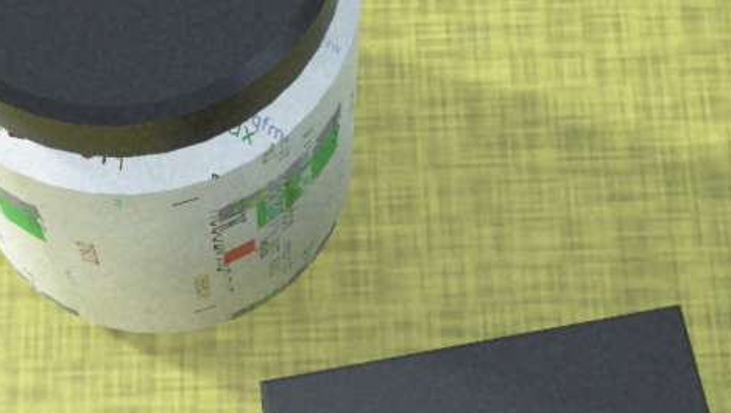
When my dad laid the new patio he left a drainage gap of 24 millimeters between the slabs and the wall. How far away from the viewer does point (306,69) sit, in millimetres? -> 259
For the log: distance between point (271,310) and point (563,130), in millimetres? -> 65
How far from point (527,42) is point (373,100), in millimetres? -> 32
